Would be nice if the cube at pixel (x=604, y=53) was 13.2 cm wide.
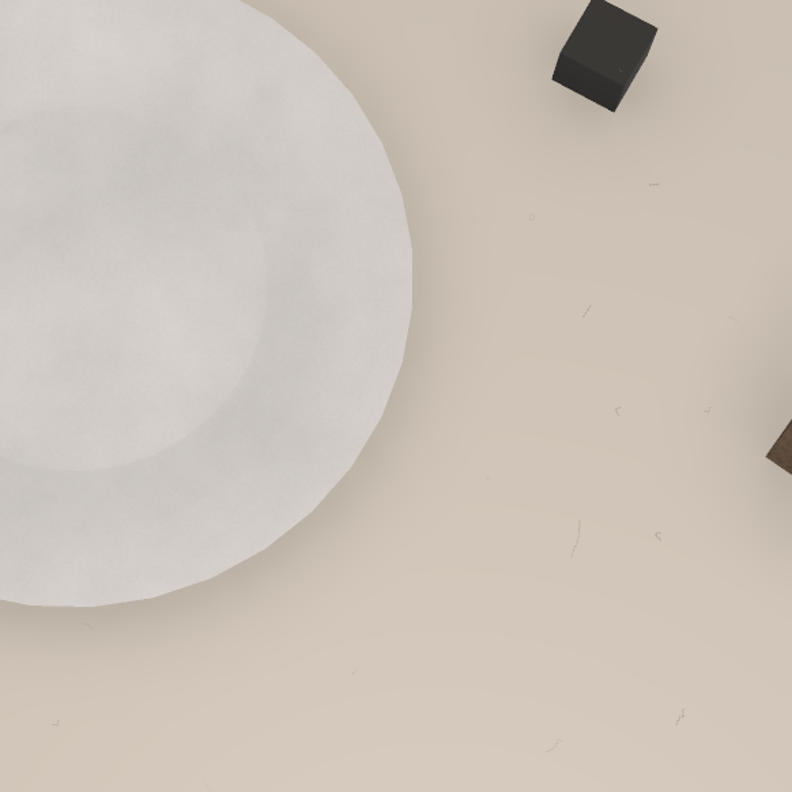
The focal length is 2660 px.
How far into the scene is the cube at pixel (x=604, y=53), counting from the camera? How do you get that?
True span ≈ 2.5 cm
Opposite edges: (570, 35), (638, 71)
Span in pixels = √((638 - 570)² + (71 - 35)²) = 77 px
Distance = focal length · true span / span in pixels = 2660 · 2.5 / 77 = 86.4 cm
